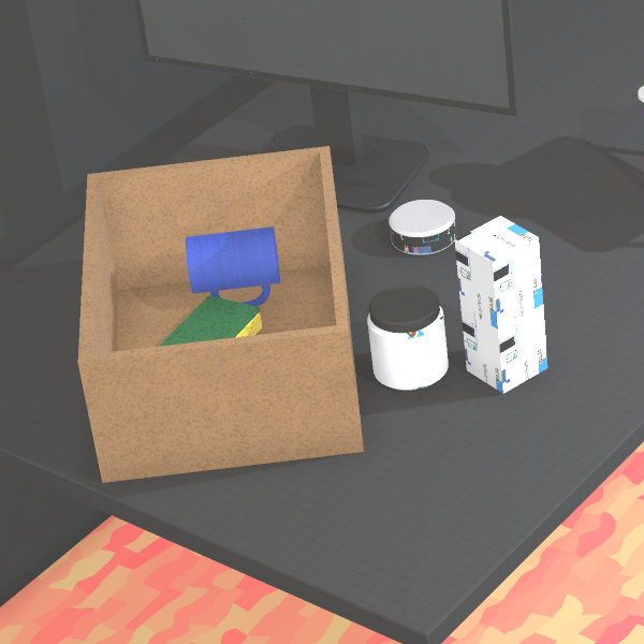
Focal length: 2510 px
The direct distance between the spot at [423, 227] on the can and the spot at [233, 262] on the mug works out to 0.27 m.
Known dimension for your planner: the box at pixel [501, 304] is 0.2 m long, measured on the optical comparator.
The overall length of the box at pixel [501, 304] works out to 0.2 m.
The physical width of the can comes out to 0.08 m.
